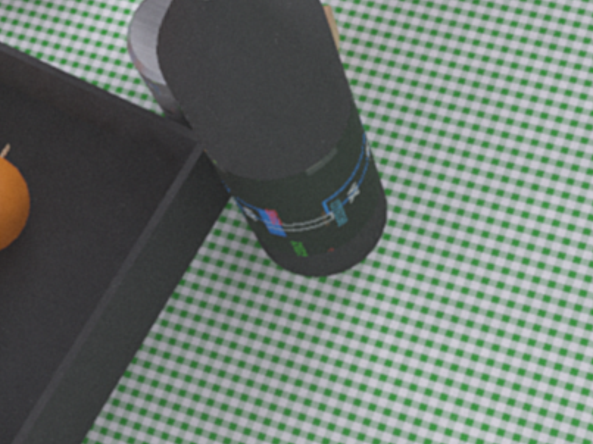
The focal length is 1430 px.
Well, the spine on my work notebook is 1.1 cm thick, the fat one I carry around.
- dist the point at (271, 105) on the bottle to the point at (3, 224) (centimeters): 28.3
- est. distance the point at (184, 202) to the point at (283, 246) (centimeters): 6.9
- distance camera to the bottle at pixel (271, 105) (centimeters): 70.1
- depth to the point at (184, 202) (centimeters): 88.7
